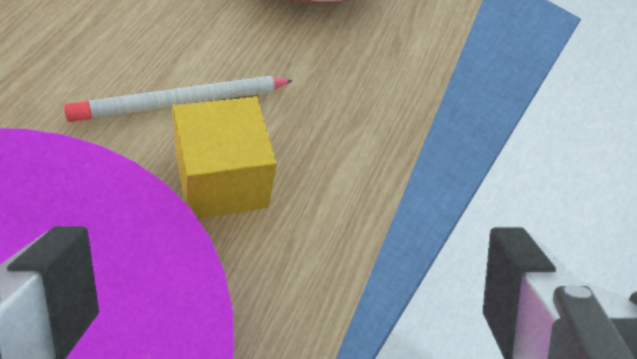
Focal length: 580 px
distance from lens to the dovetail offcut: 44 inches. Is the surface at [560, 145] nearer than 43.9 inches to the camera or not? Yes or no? No
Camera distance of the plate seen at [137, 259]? 12.3 inches
